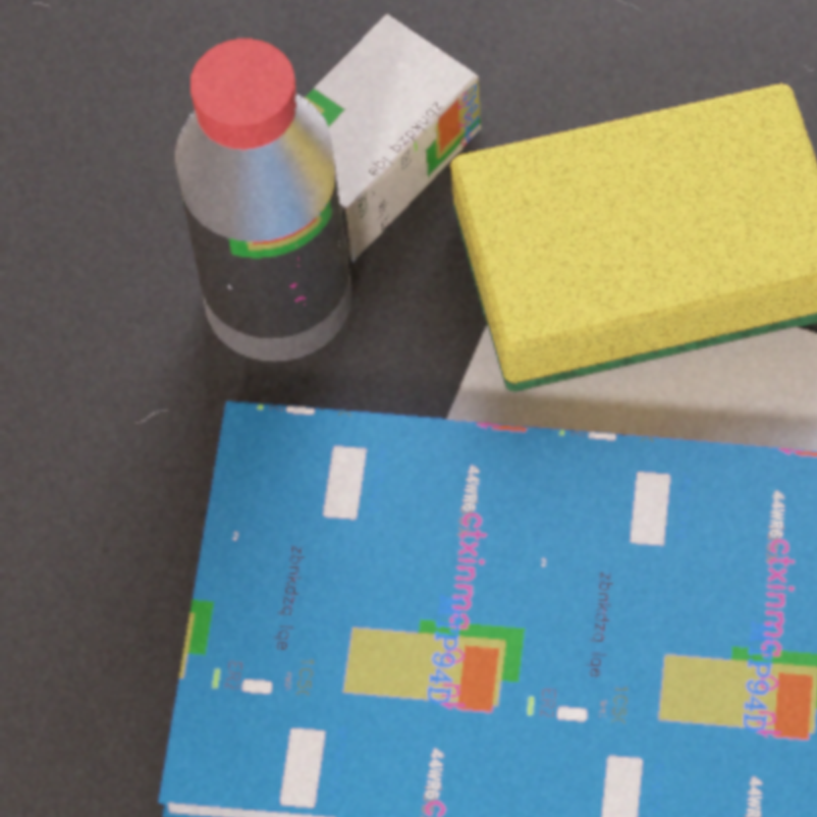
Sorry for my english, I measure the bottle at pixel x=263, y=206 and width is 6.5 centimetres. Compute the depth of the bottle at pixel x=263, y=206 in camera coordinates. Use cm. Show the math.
Actual span ~ 6.5 cm (your figure)
Endpoints: (186, 215), (337, 185)
Apparent span = sqrt((337 - 186)**2 + (215 - 185)**2) = 154 px
Focal length ~ 3530 px
Depth = focal length * actual span / apparent span = 3530 * 6.5 / 154 = 149.0 cm
